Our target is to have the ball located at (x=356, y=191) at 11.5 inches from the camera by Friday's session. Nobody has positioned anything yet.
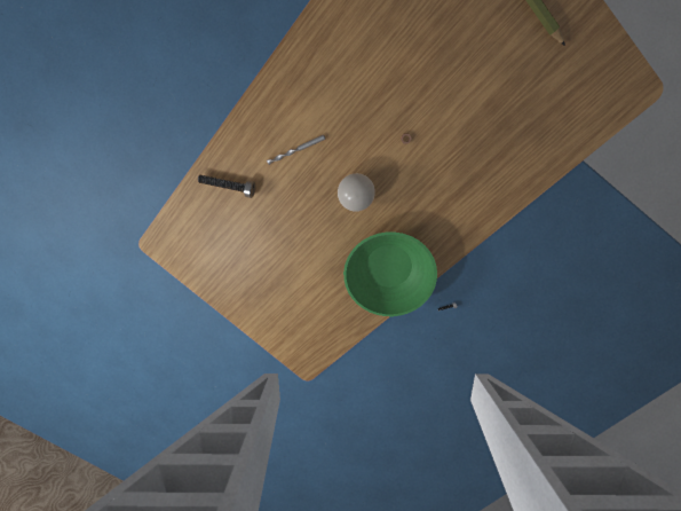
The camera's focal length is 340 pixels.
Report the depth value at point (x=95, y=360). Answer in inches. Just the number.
20.4

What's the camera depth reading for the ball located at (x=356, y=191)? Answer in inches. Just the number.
13.4

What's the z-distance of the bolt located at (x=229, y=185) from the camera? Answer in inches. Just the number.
14.9

